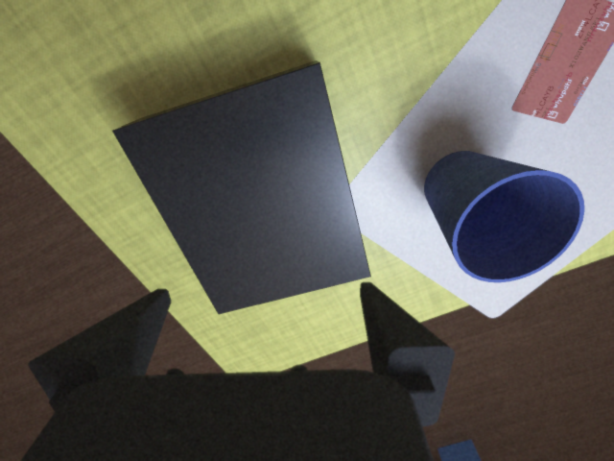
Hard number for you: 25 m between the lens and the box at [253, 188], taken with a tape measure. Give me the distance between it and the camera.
Roughly 25 centimetres. The 25 m figure must have the wrong number or unit.
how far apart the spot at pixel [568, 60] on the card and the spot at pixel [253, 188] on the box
27.2 centimetres
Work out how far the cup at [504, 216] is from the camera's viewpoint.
28.1 centimetres
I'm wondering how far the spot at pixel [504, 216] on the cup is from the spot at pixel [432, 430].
199.3 centimetres
